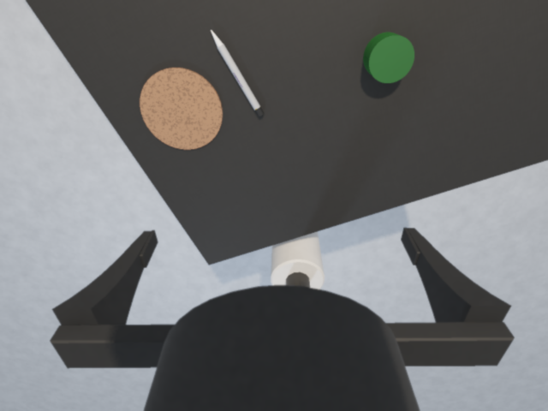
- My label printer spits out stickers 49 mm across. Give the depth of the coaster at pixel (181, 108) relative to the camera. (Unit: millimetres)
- The camera is 419 mm from the coaster at pixel (181, 108).
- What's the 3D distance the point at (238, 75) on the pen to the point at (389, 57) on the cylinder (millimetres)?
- About 169 mm apart.
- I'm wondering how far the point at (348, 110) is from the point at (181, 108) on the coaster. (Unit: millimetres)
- Roughly 210 mm.
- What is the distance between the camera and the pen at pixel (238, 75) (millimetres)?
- 392 mm or so.
